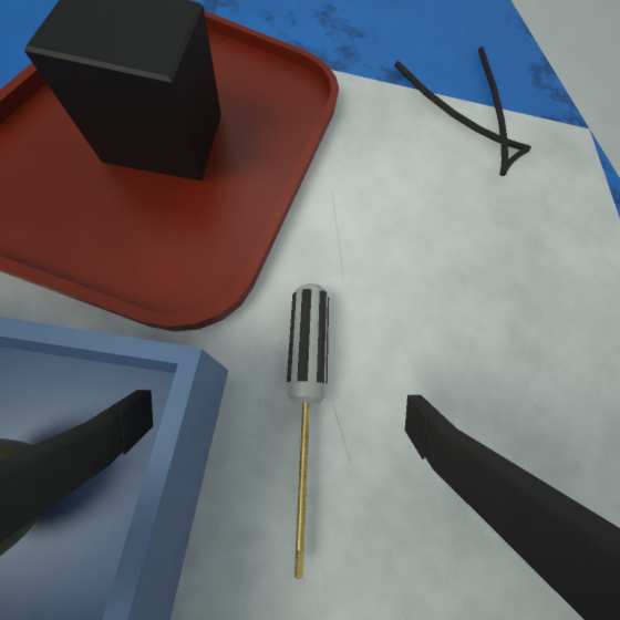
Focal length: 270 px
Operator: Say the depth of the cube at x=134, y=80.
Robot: 12.7 cm
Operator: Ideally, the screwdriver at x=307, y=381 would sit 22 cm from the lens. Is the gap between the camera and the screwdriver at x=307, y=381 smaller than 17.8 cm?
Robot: yes
